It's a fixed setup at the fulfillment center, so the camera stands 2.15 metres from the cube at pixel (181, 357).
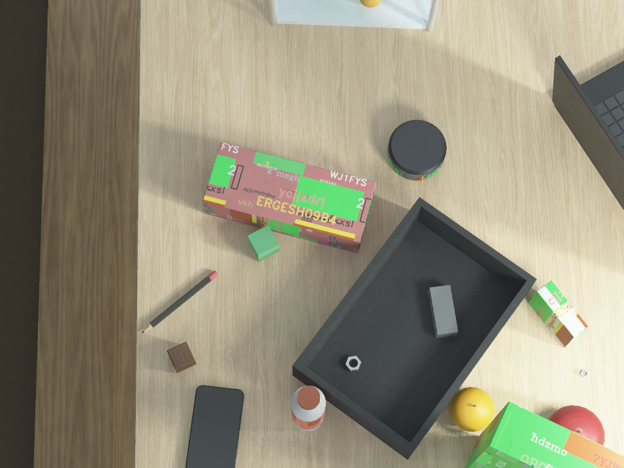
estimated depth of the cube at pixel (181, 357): 2.15 metres
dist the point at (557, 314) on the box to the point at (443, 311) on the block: 0.17 metres
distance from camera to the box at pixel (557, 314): 2.12 metres
